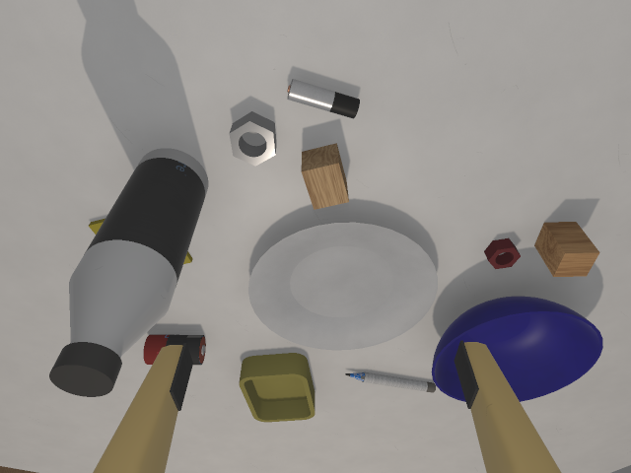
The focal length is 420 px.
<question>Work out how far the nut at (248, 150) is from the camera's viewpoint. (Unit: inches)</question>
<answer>12.7</answer>
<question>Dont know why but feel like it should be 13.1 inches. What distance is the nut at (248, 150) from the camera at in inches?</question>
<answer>12.7</answer>
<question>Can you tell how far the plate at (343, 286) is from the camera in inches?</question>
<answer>17</answer>
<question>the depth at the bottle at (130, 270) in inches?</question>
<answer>9.3</answer>
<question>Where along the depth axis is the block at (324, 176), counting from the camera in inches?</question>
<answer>12.4</answer>
